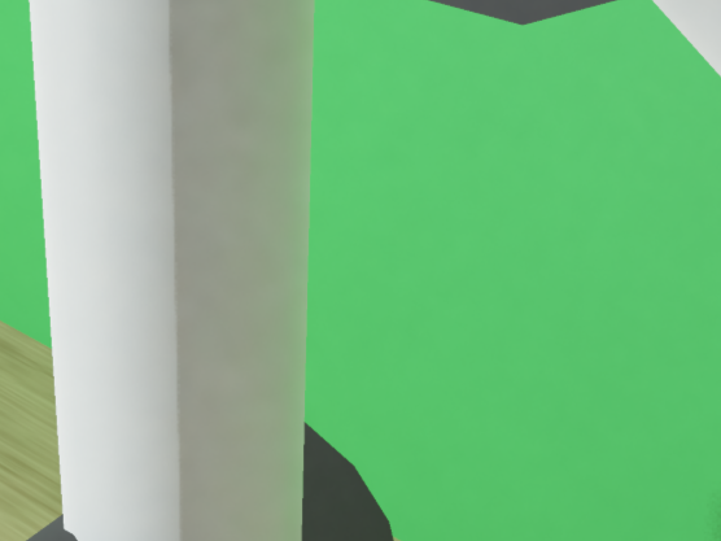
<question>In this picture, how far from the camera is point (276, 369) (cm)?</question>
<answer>43.5 cm.</answer>
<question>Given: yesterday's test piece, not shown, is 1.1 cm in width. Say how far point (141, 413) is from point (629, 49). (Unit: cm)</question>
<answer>26.9 cm.</answer>
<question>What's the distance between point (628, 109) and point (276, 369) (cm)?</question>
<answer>25.1 cm.</answer>
